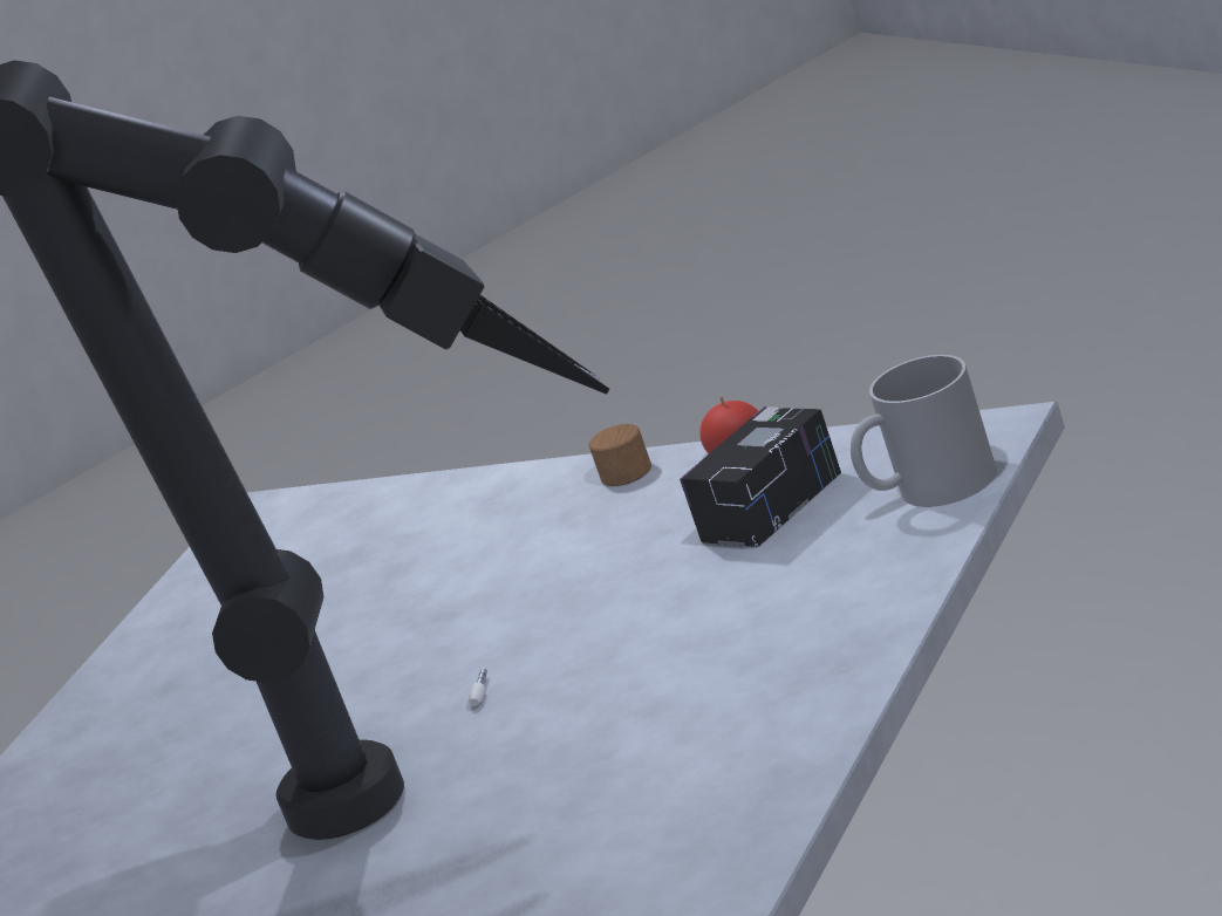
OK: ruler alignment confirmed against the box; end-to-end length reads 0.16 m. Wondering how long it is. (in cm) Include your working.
True size ≈ 16.0 cm, as given
There's nothing to calculate: the length is 16.0 cm.
